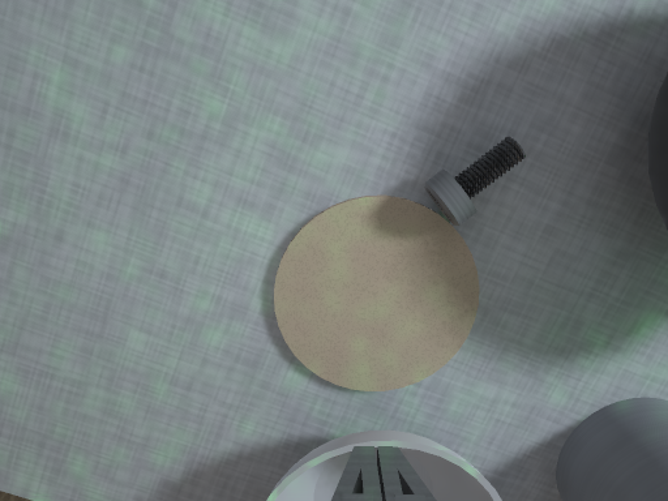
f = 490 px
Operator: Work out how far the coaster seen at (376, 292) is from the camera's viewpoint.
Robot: It's about 8.7 inches away.
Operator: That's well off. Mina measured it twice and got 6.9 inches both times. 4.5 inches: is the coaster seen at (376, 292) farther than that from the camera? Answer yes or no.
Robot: Yes
